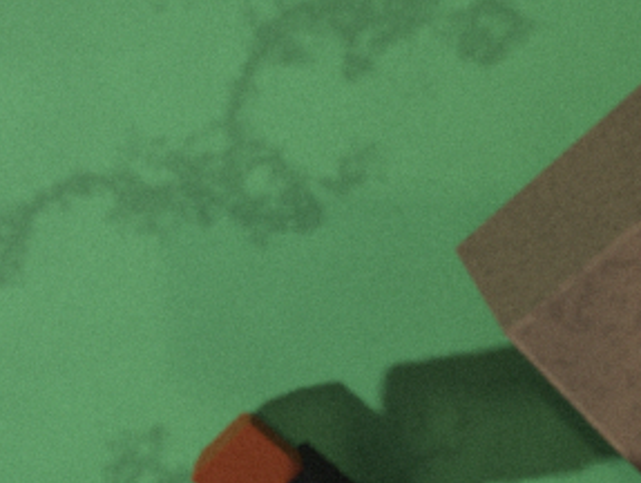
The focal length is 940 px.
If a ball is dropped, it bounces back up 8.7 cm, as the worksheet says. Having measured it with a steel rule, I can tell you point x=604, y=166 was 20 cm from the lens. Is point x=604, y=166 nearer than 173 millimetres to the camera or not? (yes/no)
no

